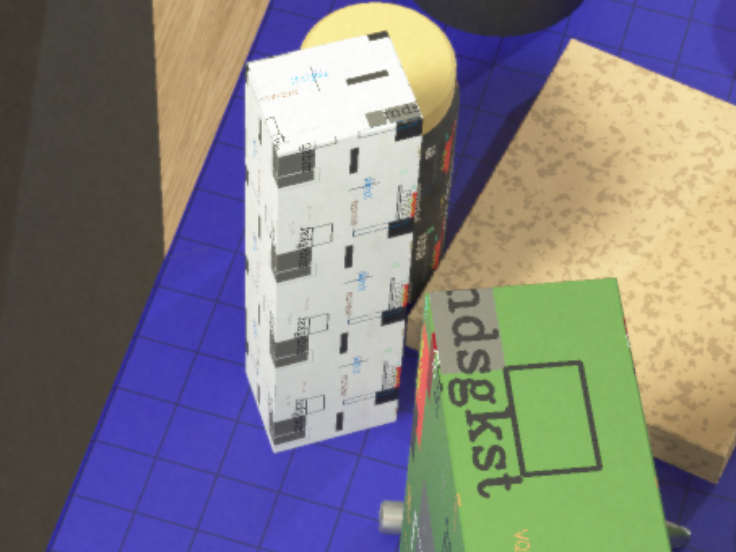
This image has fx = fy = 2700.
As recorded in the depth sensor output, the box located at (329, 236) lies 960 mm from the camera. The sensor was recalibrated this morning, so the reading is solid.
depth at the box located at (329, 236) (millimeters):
960
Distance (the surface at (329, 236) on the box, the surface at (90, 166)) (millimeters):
801
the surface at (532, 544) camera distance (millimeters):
824
